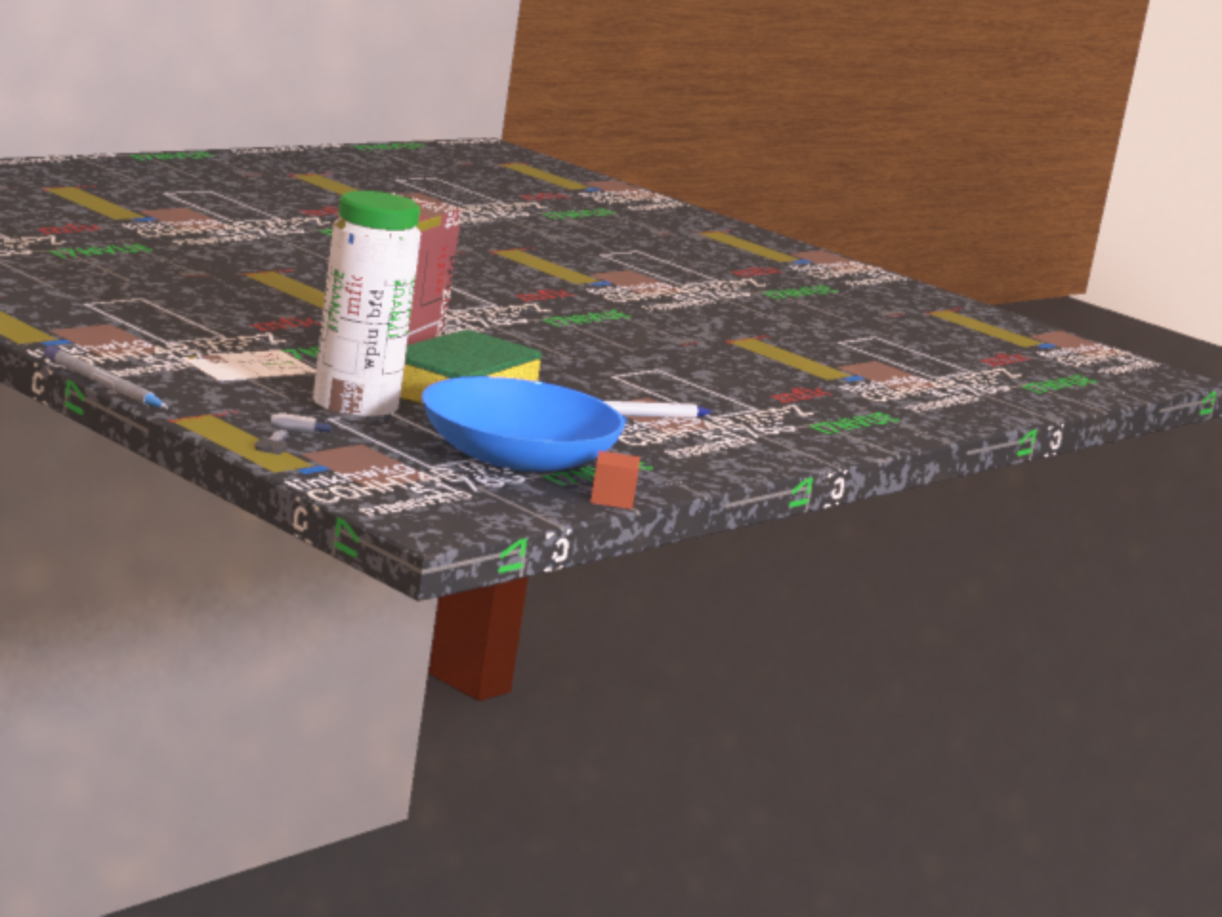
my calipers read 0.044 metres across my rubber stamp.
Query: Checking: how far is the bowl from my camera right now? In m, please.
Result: 1.7 metres, roughly.
